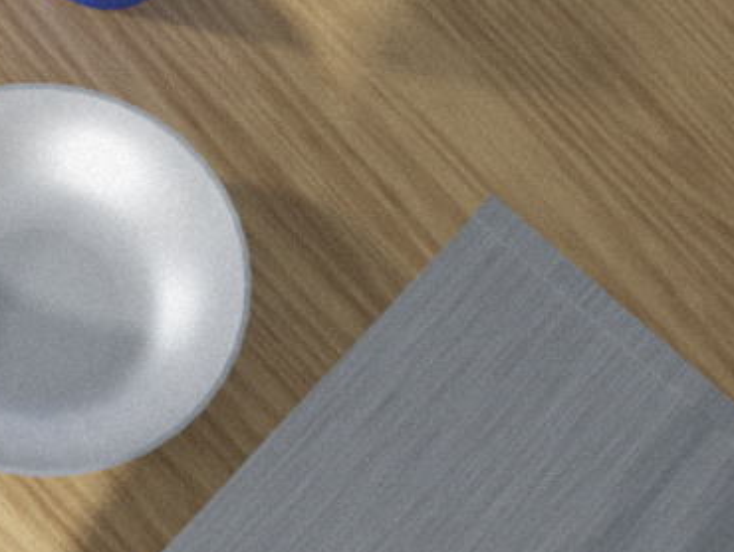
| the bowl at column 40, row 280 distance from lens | 1038 mm |
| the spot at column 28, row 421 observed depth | 1008 mm |
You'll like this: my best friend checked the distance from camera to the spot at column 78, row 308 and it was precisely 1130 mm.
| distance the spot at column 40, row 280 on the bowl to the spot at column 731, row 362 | 364 mm |
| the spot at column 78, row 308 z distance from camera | 1130 mm |
